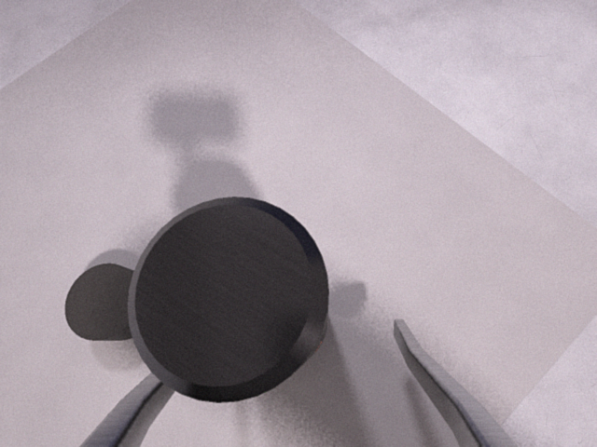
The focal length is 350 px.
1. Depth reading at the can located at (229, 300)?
8.7 centimetres
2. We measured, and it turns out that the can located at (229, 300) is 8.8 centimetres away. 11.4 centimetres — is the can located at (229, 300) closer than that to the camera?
Yep
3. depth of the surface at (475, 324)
20.8 centimetres
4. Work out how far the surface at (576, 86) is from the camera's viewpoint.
25.5 centimetres
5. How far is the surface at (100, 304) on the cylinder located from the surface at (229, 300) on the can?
15.4 centimetres
